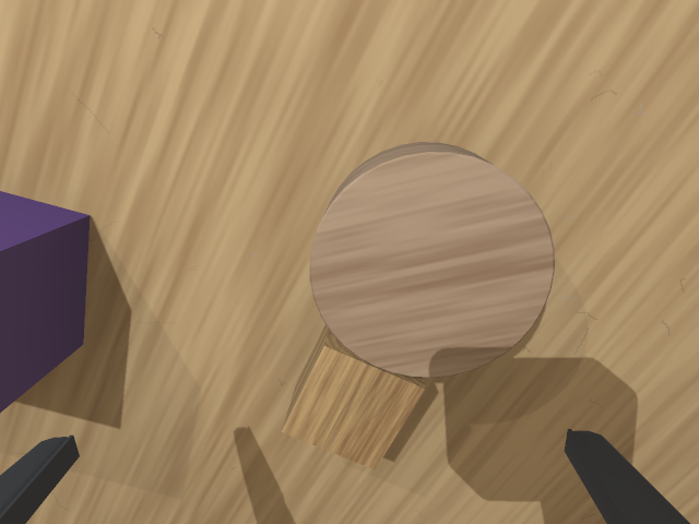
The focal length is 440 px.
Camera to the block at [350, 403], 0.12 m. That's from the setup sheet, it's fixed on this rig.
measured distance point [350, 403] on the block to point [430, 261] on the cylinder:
0.05 m
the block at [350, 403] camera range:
0.12 m
